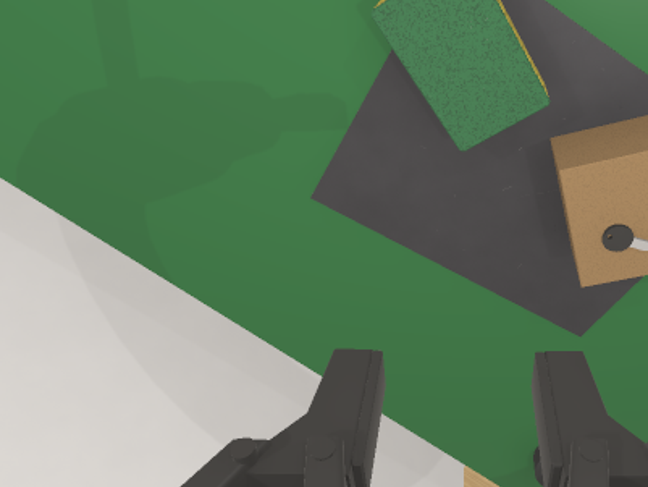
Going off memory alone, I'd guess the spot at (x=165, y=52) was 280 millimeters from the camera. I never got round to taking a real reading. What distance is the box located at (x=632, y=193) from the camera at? ~325 millimeters.
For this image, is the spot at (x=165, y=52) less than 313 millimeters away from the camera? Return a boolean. False
